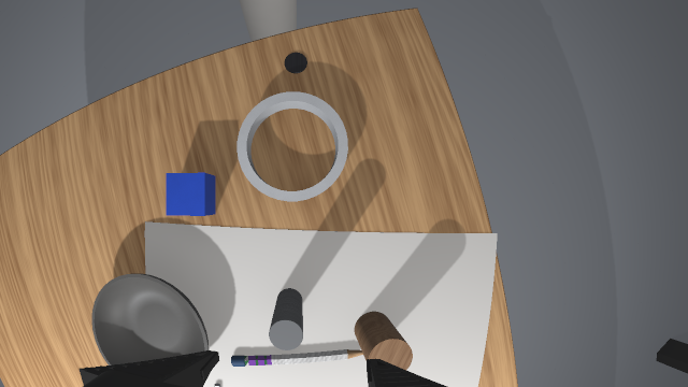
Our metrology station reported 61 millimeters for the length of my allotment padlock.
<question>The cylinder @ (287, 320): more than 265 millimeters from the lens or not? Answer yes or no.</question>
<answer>no</answer>
